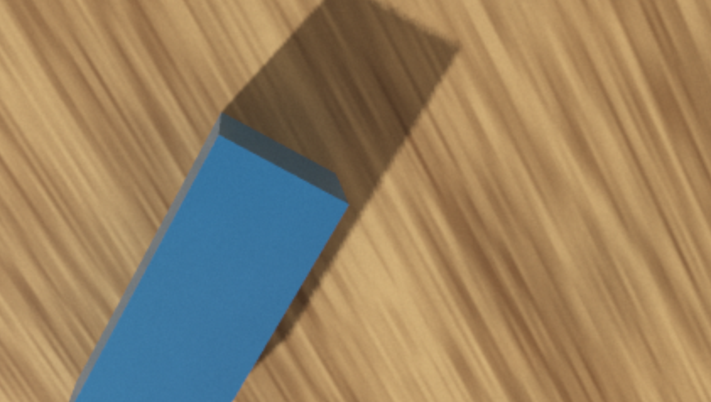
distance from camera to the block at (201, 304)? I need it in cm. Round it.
20 cm

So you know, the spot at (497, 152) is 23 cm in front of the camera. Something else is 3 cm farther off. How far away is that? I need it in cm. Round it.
26 cm

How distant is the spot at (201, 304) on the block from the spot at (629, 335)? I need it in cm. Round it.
10 cm

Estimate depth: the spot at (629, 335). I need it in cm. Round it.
24 cm

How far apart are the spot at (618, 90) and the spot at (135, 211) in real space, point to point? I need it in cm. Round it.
11 cm

